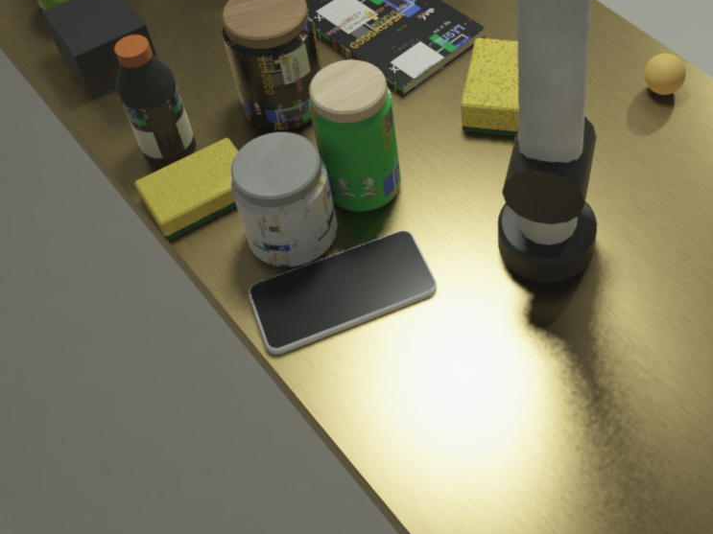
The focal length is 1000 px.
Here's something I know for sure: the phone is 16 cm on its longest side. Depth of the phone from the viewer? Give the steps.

Physical size ≈ 16.0 cm (as stated)
Opposite edges: (258, 322), (424, 258)
Size in the image = √((424 − 258)² + (322 − 258)²) = 178 px
Distance from the camera = focal length × physical size ÷ size in the image = 1000 × 16.0 ÷ 178 = 89.9 cm
